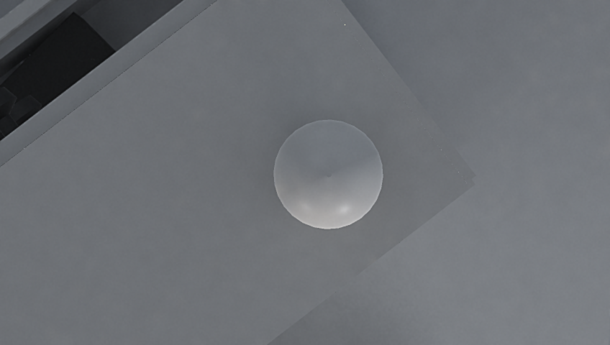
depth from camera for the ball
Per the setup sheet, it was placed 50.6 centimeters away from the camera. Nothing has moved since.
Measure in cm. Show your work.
Distance ≈ 50.6 cm (given)
So the depth is 50.6 cm.
